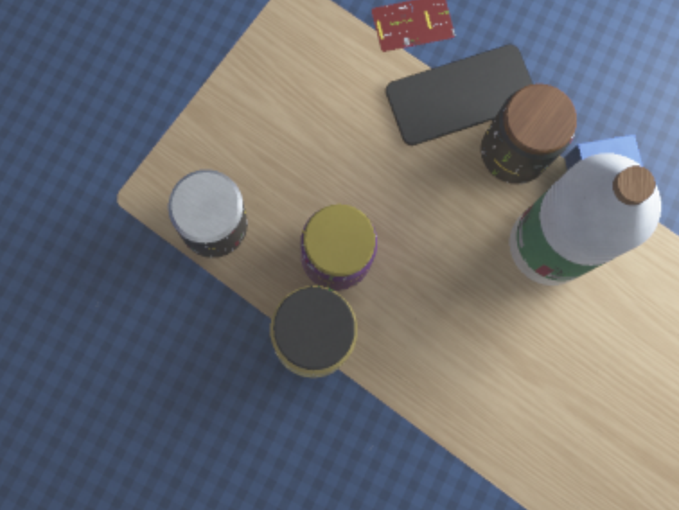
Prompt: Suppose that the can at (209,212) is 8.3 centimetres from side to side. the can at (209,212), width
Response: Edge to edge, the can at (209,212) spans 8.3 centimetres.

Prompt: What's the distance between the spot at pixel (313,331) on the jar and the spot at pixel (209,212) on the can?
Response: The 3D distance between the spot at pixel (313,331) on the jar and the spot at pixel (209,212) on the can comes to 18.2 centimetres.

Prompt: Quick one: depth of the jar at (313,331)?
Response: The range from the camera to the jar at (313,331) is 121.9 centimetres.

